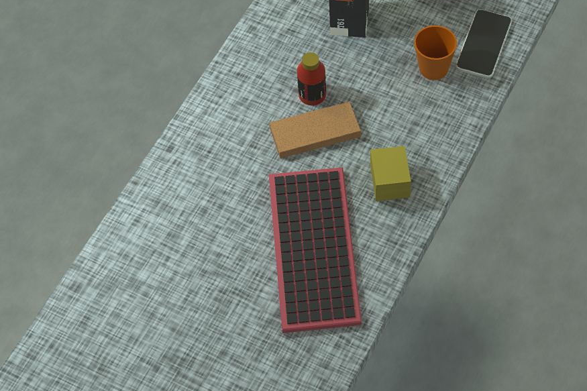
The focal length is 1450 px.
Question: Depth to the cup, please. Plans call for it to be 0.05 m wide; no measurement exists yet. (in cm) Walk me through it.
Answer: Physical size ≈ 6.9 cm
Edge pixels: (416, 52), (453, 52)
Apparent size = 453 − 416 = 37 px
Distance = focal length × physical size ÷ apparent size = 1450 × 6.9 ÷ 37 = 270.4 cm
